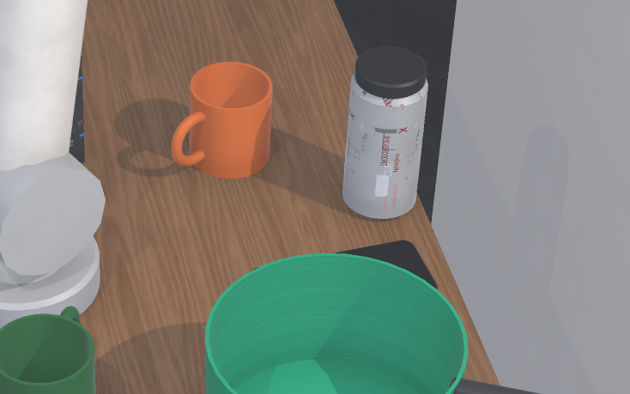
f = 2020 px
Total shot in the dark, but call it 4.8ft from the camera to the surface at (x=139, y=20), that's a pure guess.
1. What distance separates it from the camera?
The depth is 6.7ft.
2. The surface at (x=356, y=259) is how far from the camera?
Around 5.3ft.
